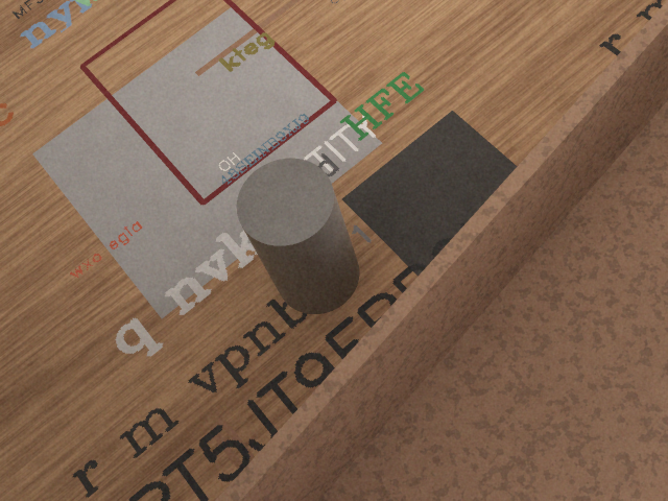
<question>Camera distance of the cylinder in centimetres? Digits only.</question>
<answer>32</answer>
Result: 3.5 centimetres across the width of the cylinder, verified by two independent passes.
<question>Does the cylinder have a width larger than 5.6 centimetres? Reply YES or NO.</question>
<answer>NO</answer>
